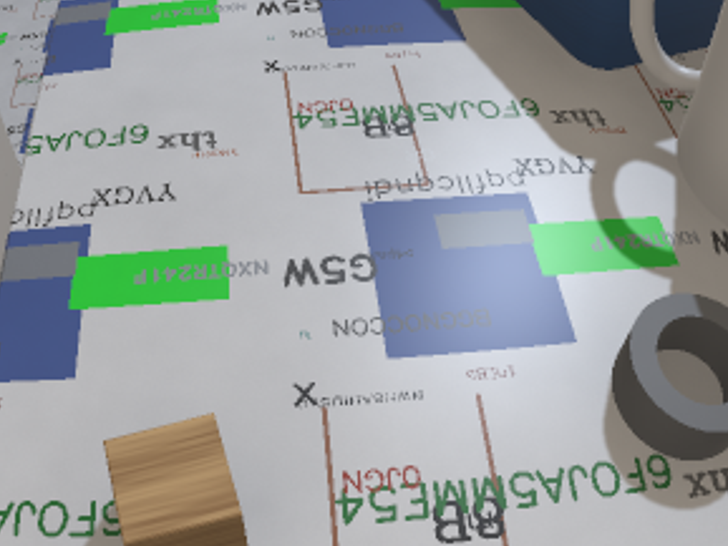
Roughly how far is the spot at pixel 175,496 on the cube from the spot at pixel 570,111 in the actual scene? 23.3 centimeters
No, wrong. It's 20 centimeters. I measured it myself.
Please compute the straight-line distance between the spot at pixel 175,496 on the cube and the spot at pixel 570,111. 20 centimeters
